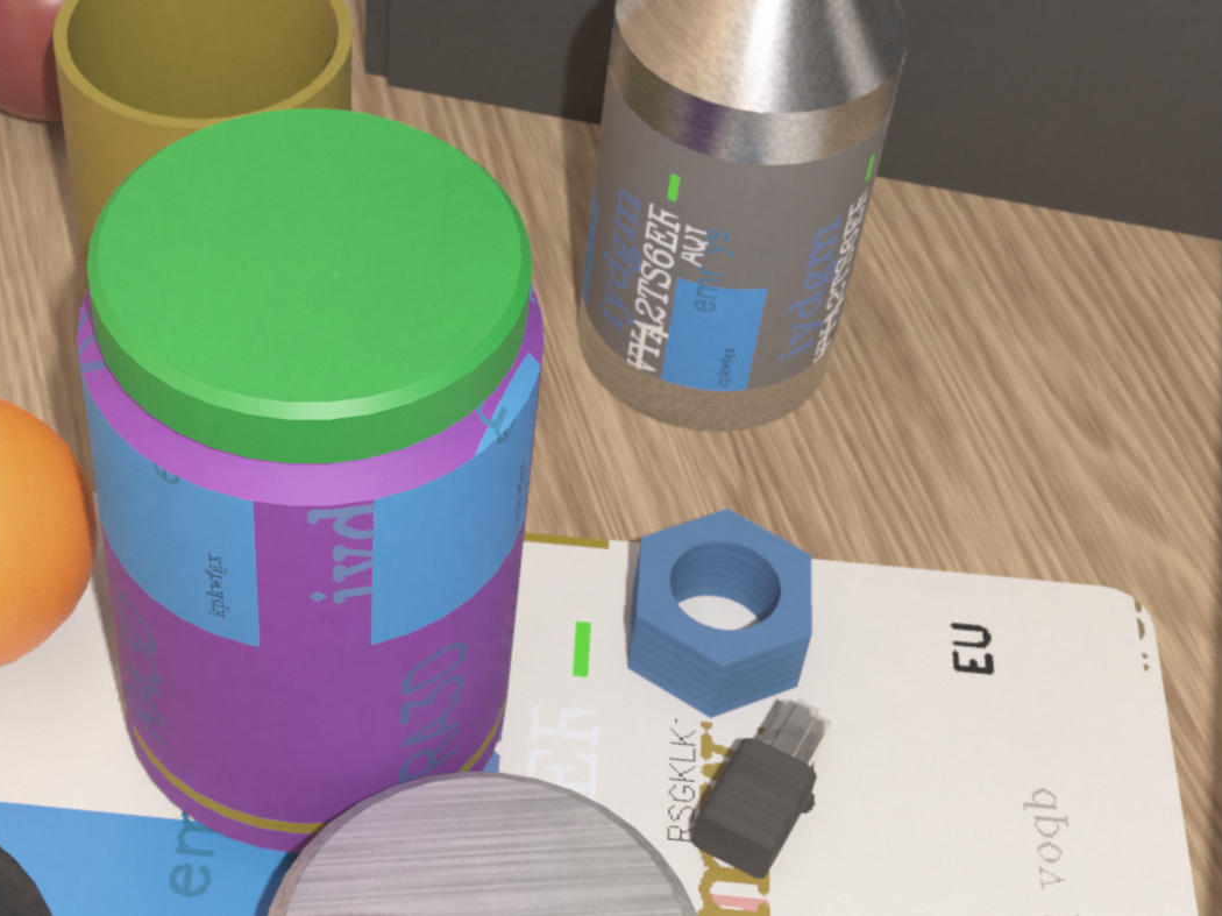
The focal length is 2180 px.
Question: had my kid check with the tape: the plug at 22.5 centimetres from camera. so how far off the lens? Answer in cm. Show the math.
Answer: Distance from the camera: about 22.5 cm (your figure)
So the depth is 22.5 cm.
